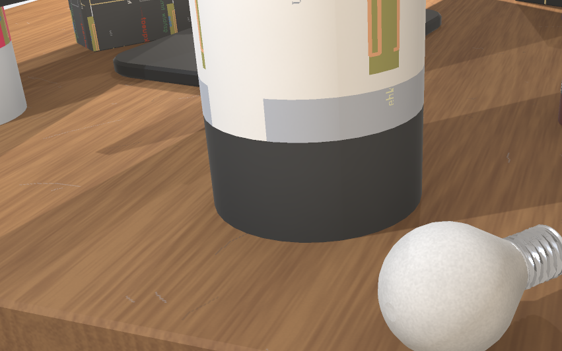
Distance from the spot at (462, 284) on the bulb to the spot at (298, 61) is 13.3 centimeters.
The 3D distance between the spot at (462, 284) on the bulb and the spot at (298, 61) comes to 13.3 centimeters.
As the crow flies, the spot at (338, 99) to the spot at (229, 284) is 9.9 centimeters.
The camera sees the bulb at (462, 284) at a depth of 24.5 centimeters.
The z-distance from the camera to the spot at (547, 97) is 54.5 centimeters.
